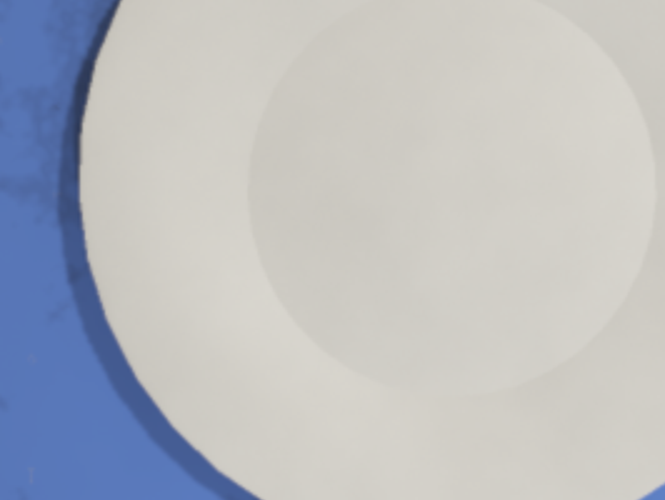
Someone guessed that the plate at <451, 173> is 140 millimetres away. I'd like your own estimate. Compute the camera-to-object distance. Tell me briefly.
It's 331 millimetres away.
